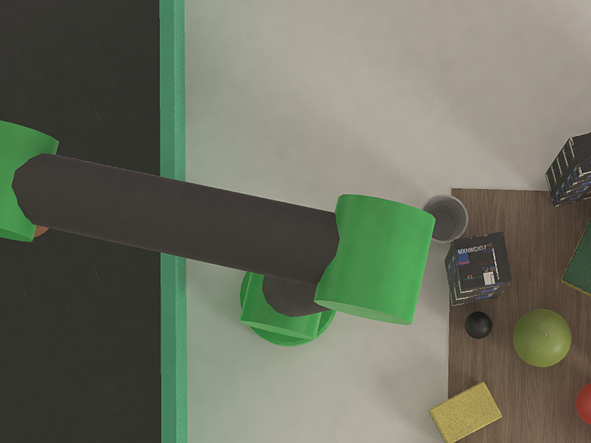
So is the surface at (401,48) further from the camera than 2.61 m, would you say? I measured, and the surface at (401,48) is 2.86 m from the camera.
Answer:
Yes
